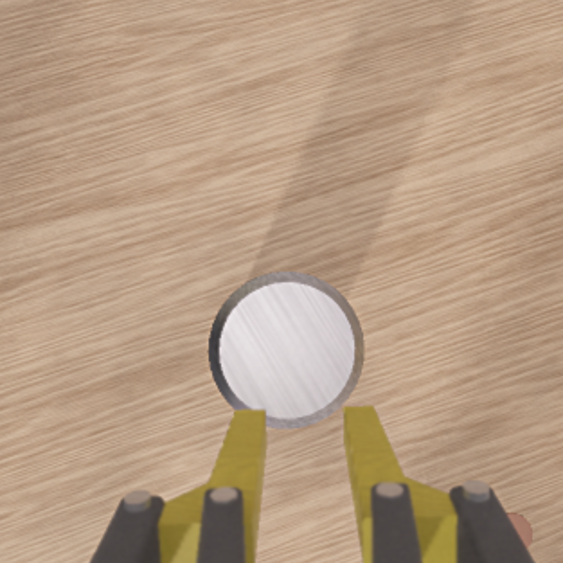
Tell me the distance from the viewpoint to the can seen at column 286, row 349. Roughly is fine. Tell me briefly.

Approximately 22 centimetres.

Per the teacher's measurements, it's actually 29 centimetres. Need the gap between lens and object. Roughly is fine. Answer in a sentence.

It's 29 centimetres, as stated.

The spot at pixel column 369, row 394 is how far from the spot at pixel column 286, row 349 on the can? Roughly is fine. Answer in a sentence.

I get 20 centimetres.

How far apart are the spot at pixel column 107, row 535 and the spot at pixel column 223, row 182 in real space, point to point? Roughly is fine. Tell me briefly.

Straight line: 36 centimetres.

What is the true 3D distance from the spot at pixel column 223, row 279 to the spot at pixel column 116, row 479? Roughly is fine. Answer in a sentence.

I get 16 centimetres.

